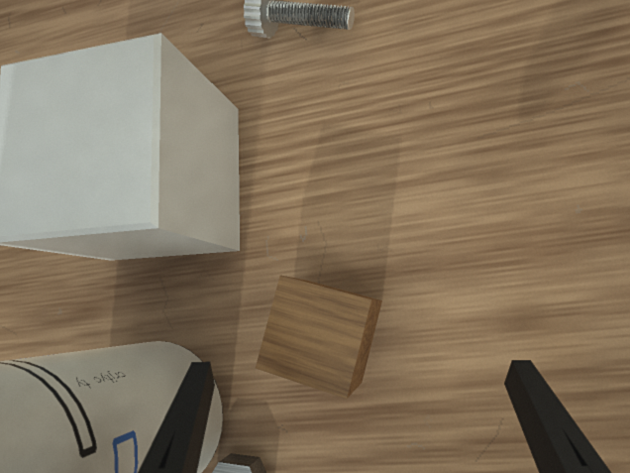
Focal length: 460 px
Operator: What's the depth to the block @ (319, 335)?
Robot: about 5.3 inches
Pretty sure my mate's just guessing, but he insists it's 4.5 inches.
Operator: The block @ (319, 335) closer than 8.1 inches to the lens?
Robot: yes
